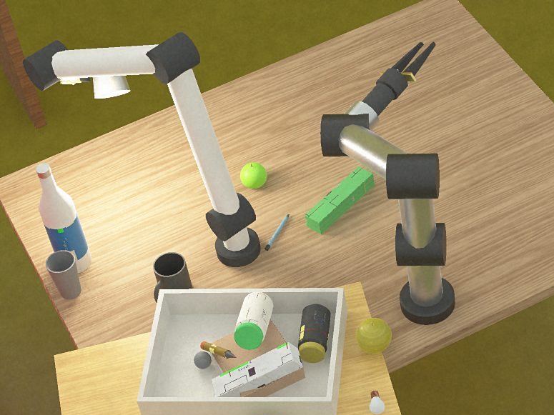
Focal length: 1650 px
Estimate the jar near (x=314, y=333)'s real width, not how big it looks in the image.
6 cm.
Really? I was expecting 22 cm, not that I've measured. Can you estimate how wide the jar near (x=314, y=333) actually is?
6 cm.
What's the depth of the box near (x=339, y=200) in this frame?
372 cm.
